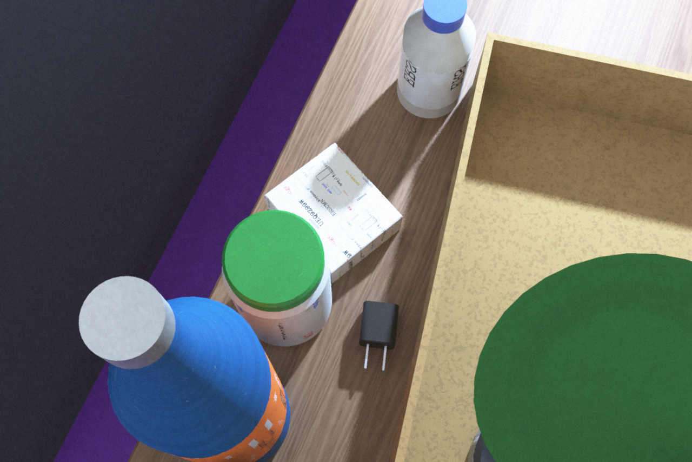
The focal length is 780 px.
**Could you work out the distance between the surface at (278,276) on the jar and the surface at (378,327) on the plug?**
11.1 cm.

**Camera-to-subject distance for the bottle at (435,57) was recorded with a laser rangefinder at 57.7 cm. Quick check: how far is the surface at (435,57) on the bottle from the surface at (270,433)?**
29.2 cm.

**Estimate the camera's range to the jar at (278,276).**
49.1 cm.

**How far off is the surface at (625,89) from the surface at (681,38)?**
11.9 cm.

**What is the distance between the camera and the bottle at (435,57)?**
57.7 cm.

